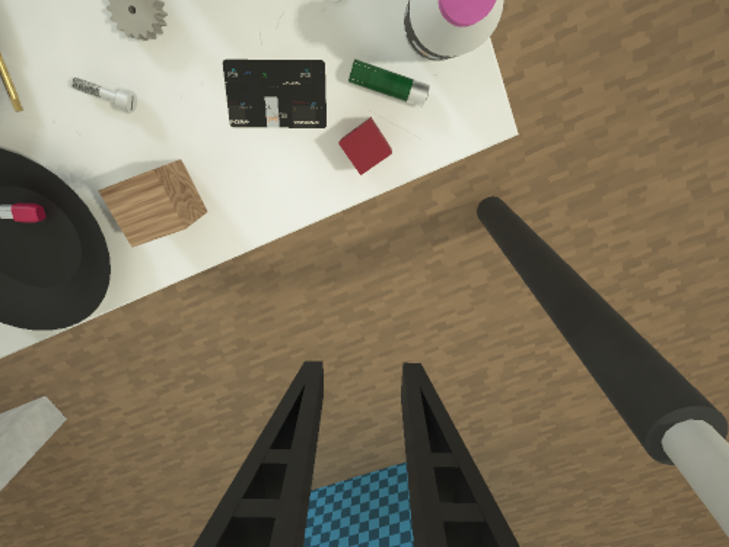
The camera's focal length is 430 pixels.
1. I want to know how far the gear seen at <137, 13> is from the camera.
0.332 m.
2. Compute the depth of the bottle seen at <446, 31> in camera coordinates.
0.25 m.
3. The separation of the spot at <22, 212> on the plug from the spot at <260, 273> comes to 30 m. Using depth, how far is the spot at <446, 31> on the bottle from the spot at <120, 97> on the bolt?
0.272 m.
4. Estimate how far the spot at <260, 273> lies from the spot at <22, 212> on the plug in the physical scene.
I think there's been a mix-up: it looks like 1.057 m, not 30 m.
